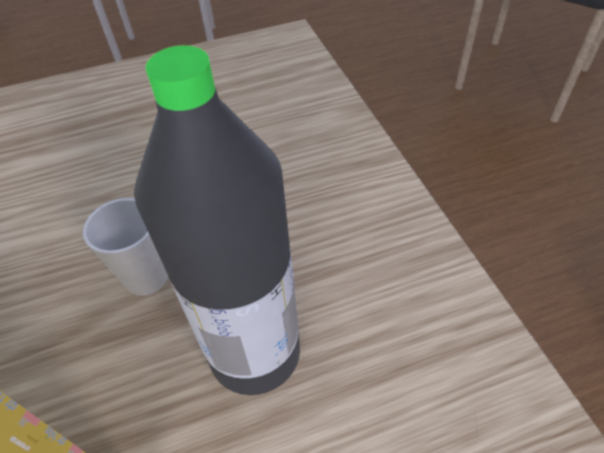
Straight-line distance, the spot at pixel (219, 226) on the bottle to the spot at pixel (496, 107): 74.6 inches.
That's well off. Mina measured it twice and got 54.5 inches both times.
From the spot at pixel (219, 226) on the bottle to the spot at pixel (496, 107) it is 54.5 inches.
